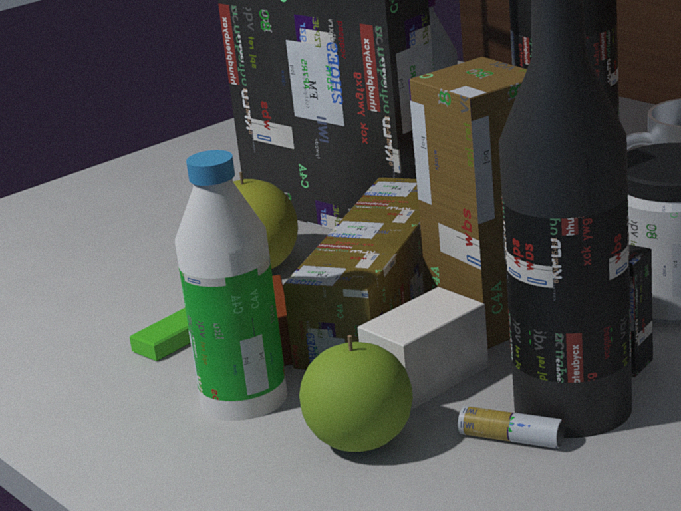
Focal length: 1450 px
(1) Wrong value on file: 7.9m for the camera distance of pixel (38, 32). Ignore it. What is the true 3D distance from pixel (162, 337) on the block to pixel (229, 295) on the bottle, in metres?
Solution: approx 0.147m
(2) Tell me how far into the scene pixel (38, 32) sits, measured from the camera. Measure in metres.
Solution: 5.336m.
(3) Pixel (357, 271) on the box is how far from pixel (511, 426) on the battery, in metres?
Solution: roughly 0.172m
